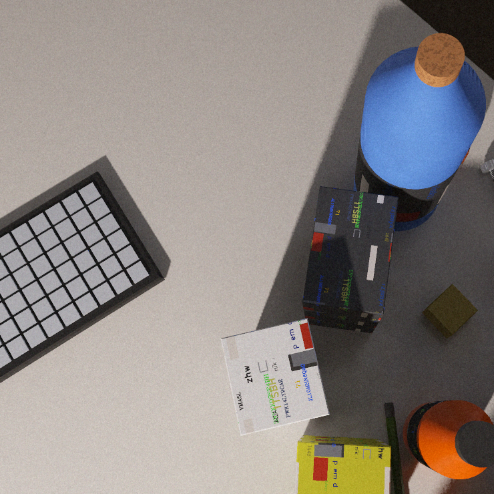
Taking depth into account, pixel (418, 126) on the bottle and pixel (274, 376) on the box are 8.1 inches apart.
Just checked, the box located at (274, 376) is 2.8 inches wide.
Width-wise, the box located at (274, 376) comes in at 2.8 inches.
